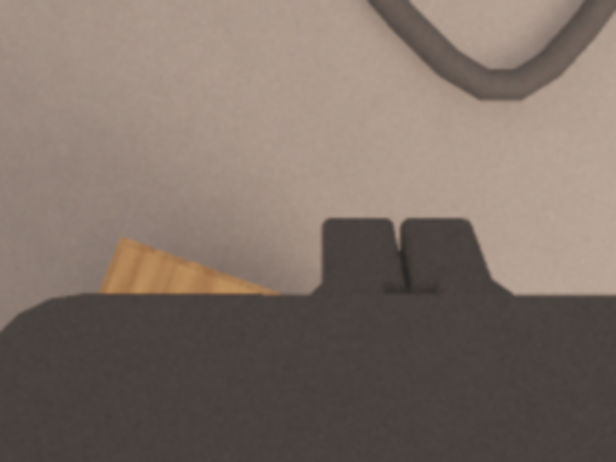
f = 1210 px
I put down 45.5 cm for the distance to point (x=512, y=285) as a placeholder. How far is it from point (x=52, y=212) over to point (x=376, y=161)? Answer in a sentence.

My estimate is 6.2 cm.

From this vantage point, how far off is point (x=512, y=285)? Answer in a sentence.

It's about 23.1 cm away.

